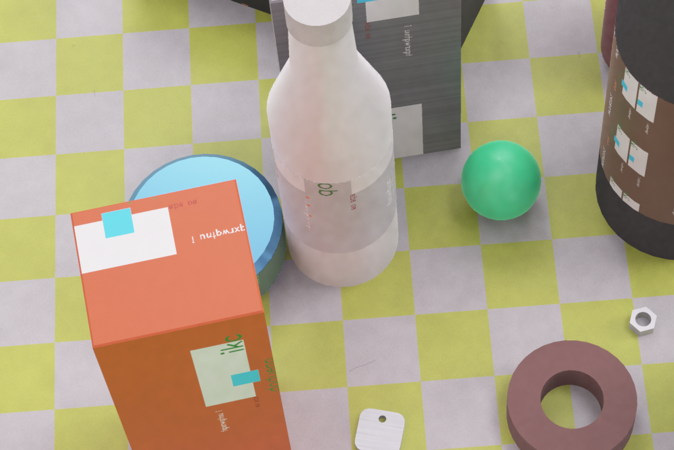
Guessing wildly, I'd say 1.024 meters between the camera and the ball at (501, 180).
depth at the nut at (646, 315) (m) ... 1.068
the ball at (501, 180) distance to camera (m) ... 1.068
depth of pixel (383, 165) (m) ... 0.998
